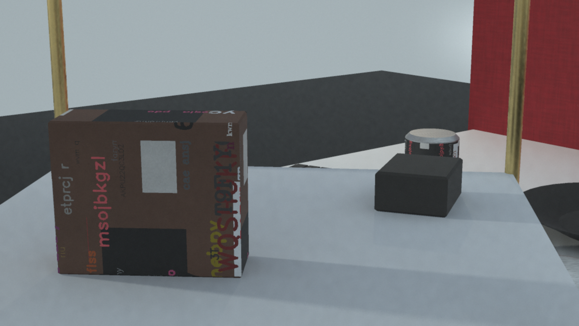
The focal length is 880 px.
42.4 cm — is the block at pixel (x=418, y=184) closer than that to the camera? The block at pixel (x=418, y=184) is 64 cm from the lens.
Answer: no
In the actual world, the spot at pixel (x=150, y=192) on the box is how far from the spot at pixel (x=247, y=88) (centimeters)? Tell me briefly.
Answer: 816.1 cm
